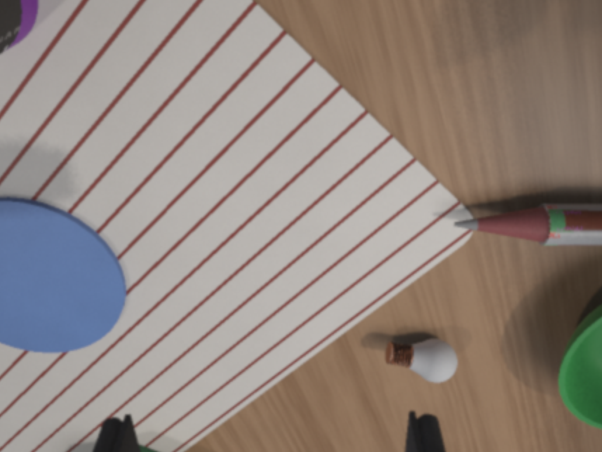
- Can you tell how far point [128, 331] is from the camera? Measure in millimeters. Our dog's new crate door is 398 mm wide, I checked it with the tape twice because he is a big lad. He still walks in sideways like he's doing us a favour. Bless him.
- 309 mm
